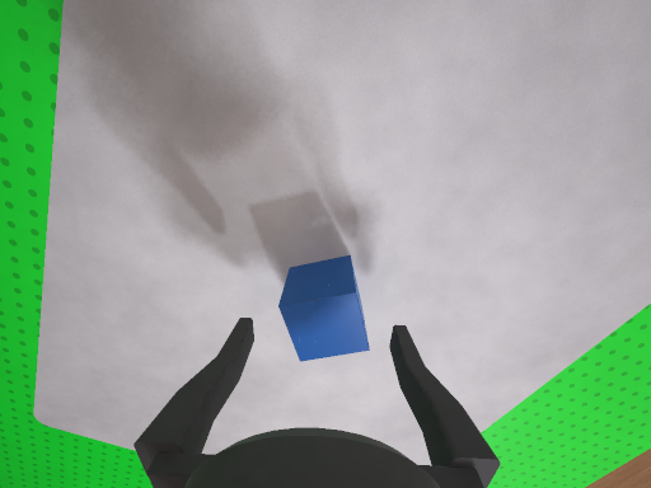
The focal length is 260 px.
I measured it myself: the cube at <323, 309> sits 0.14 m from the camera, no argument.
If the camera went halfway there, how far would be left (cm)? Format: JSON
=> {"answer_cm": 7}
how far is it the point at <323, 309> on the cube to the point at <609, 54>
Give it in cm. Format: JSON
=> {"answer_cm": 18.9}
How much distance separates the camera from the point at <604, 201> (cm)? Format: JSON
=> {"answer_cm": 15.6}
